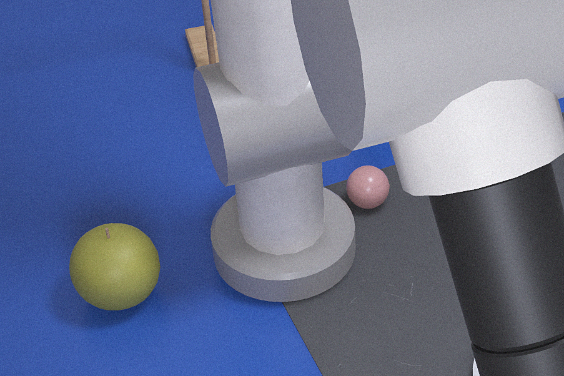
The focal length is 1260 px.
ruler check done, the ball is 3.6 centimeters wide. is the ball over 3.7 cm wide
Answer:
Nope
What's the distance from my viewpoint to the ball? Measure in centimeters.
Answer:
108.2 cm
